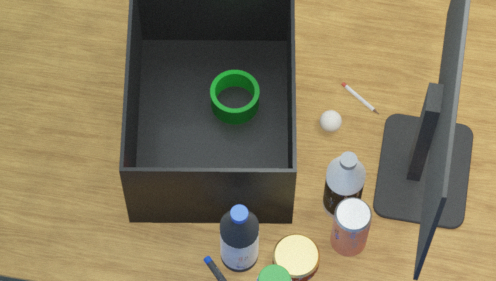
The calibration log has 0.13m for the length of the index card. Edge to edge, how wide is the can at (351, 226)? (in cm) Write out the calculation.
Distance ≈ 214.7 cm
Edges: (333, 223), (368, 230)
Size in the image = √((368 - 333)² + (230 - 223)²) = 36 px
Focal length ≈ 1230 px
Physical size = distance · size in the image / focal length = 214.7 · 36 / 1230 = 6.3 cm
